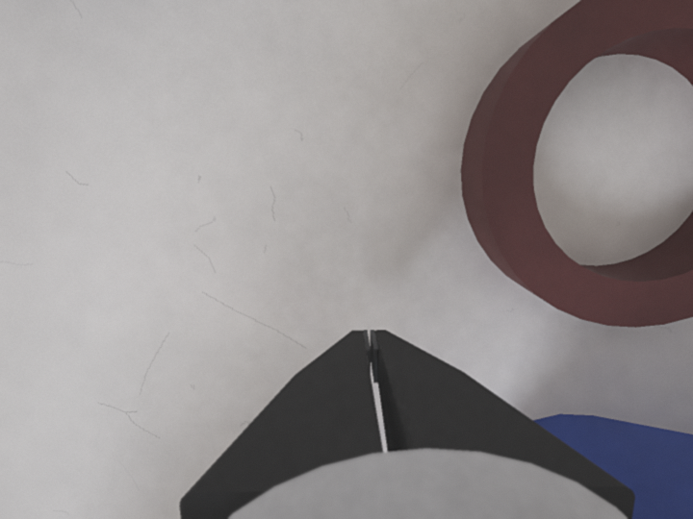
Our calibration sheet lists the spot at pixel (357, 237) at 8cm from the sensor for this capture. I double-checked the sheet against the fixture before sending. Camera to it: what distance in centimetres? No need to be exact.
8cm
